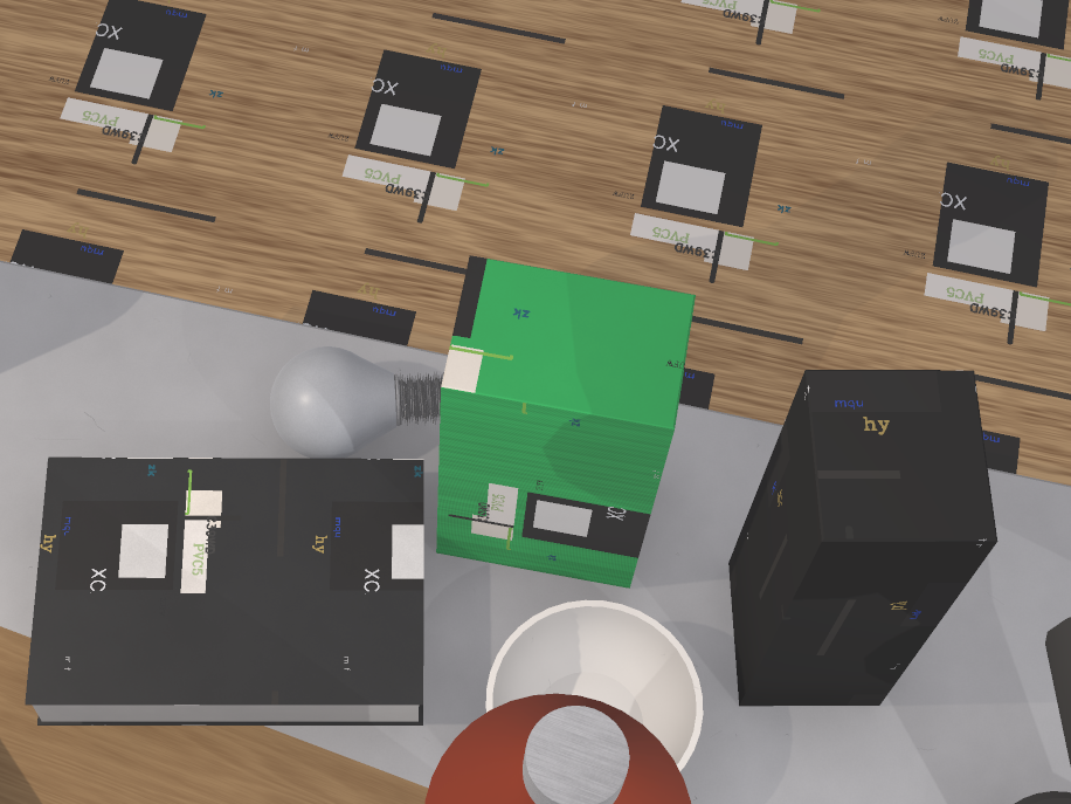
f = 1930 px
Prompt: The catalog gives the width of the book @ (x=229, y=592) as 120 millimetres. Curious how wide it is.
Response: 120 millimetres

